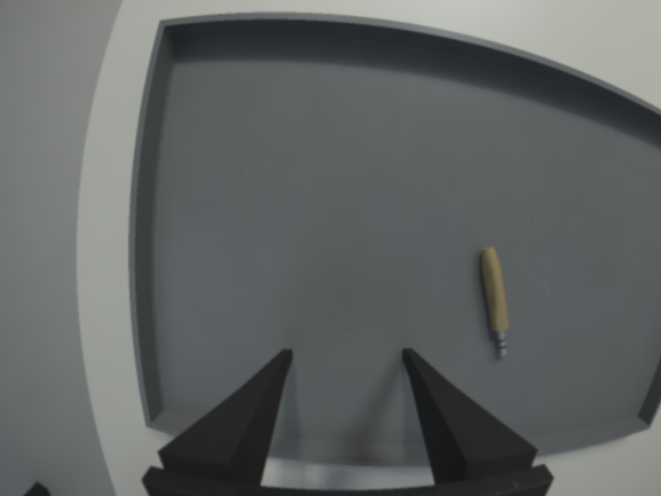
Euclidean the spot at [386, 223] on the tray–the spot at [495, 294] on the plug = 5.3 centimetres
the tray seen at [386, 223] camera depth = 13 centimetres
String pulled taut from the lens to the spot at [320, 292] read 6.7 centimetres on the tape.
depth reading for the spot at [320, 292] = 6.7 centimetres
